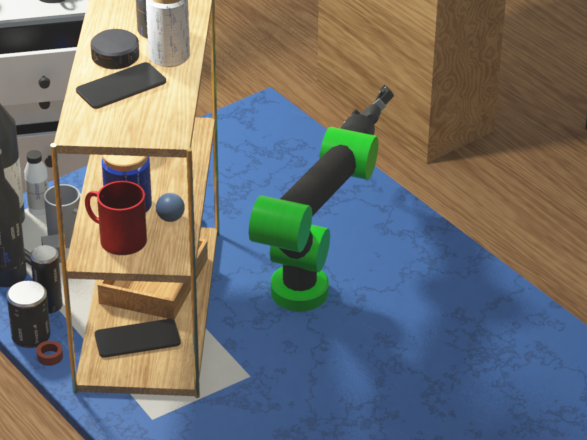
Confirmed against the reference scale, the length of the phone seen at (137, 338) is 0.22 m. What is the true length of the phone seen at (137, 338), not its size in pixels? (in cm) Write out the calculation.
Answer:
Real span ≈ 22.0 cm, as given
There's nothing to calculate: the length is 22.0 cm.
